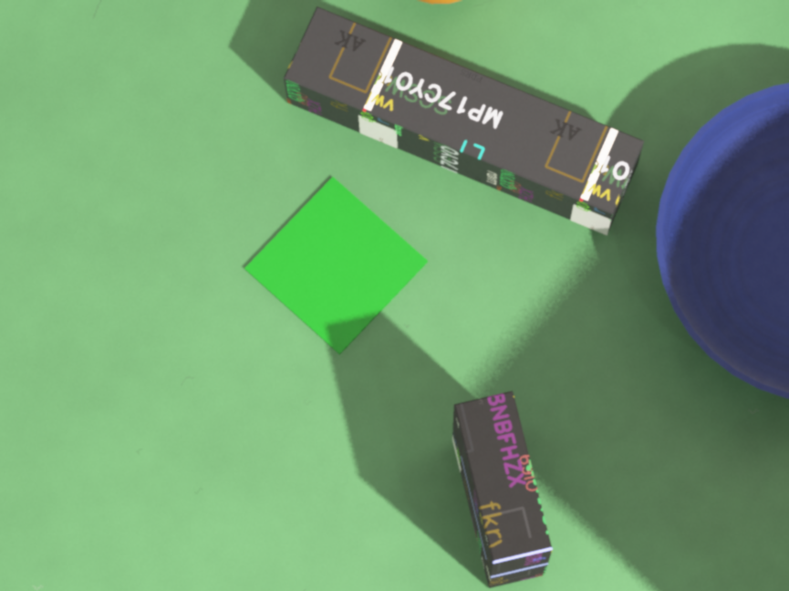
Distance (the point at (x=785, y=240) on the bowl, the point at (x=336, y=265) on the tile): 23 cm
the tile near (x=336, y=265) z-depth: 125.7 cm
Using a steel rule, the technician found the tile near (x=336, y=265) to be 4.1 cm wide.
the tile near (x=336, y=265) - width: 4.1 cm
